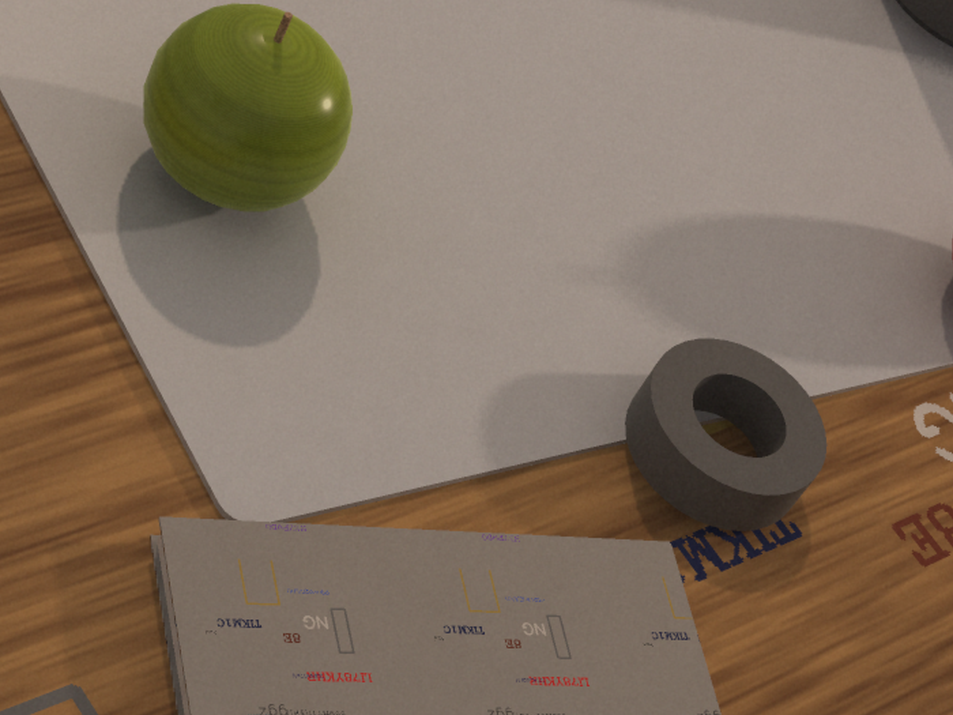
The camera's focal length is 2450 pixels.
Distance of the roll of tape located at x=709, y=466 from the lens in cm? 73.2
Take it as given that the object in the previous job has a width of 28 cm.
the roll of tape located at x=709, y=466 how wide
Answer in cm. 5.8
